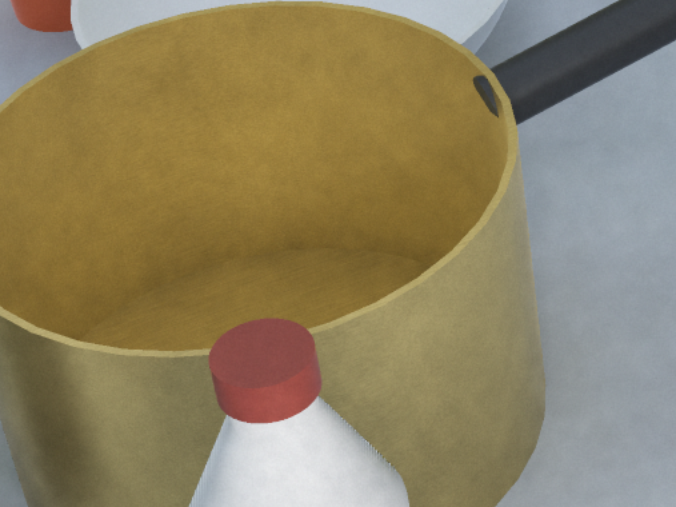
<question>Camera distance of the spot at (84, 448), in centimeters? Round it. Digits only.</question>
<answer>112</answer>
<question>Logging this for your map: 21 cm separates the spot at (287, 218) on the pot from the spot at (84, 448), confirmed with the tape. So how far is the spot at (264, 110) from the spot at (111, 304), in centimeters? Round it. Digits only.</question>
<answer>11</answer>
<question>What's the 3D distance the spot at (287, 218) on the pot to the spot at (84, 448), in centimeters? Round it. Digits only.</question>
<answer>21</answer>
